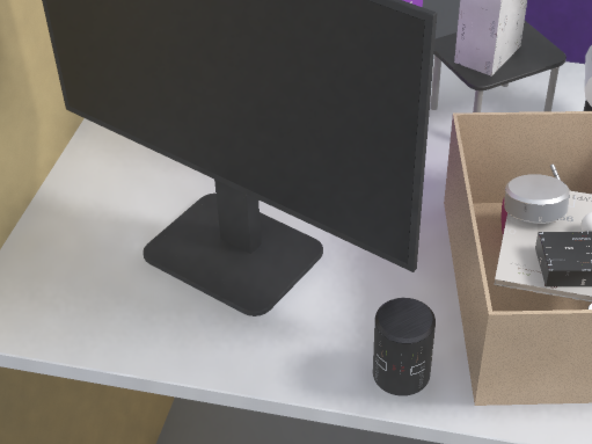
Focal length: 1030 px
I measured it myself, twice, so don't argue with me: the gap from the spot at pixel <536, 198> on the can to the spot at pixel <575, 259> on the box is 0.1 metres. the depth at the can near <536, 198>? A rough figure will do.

1.2 metres

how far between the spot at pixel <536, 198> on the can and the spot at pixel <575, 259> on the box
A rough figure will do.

0.1 metres

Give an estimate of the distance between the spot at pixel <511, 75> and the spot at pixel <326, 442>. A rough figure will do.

1 metre

